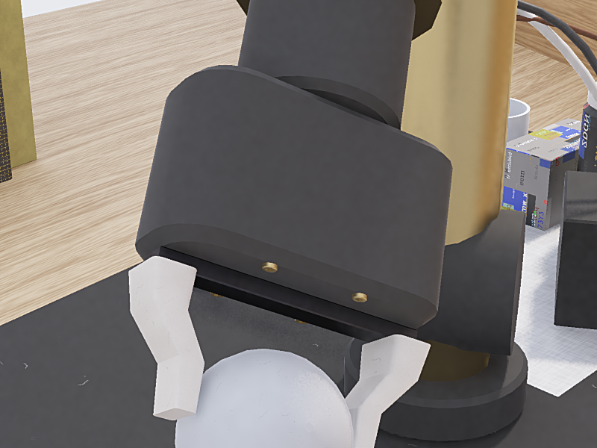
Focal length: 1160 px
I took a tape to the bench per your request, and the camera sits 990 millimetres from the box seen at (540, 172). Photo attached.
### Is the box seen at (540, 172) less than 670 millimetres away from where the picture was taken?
No

